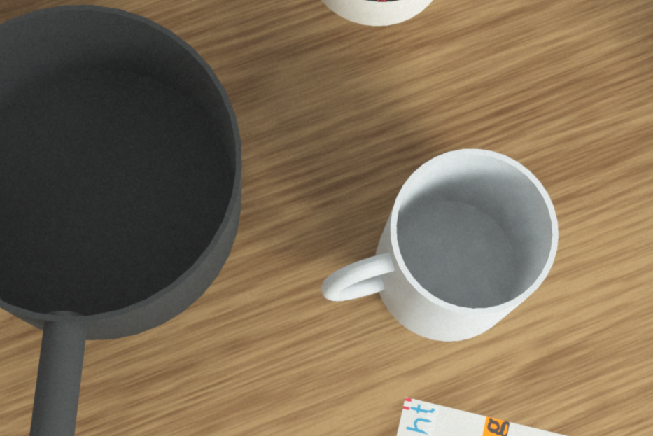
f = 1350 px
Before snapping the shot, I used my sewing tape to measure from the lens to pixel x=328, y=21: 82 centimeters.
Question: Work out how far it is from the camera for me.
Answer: 82 centimeters

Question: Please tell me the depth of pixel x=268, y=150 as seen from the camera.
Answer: 80.1 centimeters

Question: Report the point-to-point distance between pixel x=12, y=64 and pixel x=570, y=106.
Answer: 32.9 centimeters

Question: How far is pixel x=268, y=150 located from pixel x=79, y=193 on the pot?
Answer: 11.3 centimeters

